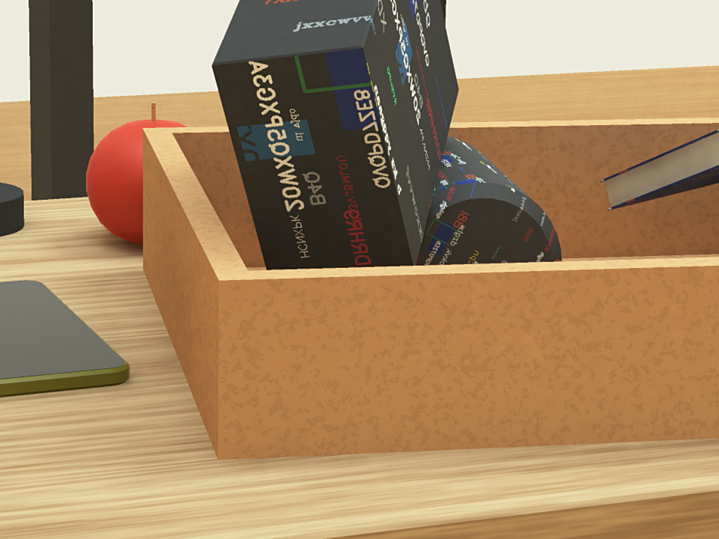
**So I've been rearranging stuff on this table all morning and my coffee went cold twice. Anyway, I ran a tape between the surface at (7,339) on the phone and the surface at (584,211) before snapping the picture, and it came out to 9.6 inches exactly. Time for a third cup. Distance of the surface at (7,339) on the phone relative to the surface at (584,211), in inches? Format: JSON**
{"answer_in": 9.6}

